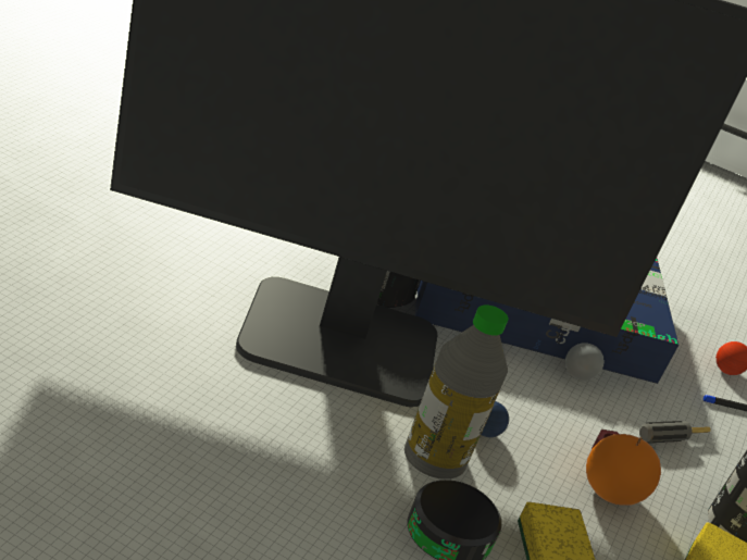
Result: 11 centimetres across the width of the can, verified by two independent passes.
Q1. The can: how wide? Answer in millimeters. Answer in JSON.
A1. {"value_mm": 110}

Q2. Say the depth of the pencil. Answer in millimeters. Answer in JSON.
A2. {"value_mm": 1765}

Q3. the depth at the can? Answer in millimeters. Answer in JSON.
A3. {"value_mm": 1343}

